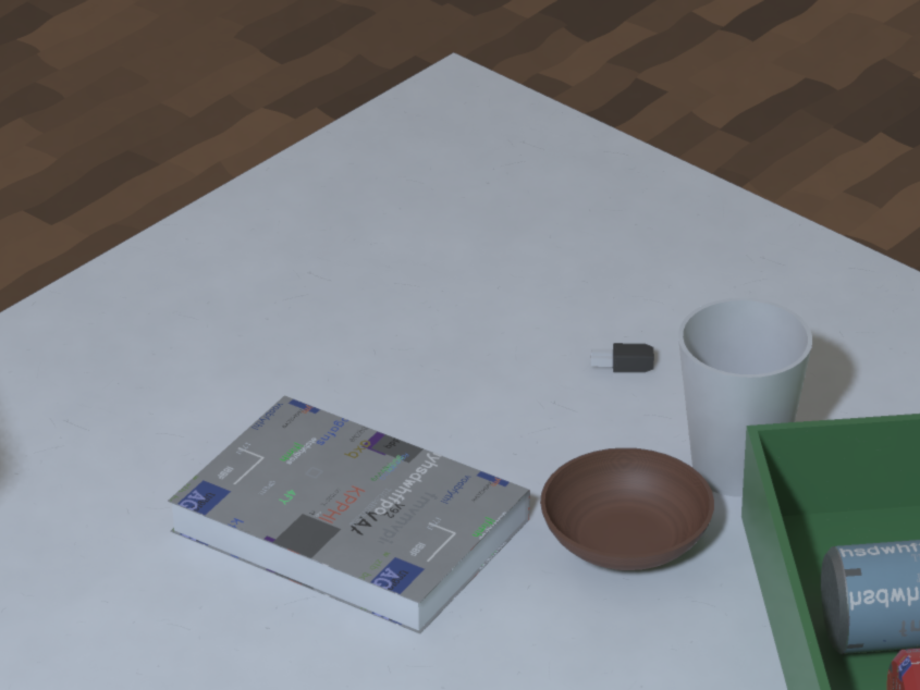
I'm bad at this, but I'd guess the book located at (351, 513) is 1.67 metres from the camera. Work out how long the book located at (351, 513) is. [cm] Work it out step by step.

Depth ~ 200.5 cm
Edges: (216, 456), (484, 565)
Size in pixels = sqrt((484 - 216)**2 + (565 - 456)**2) = 289 px
Focal length ~ 3140 px
Real size = depth * size in pixels / focal length = 200.5 * 289 / 3140 = 18.5 cm
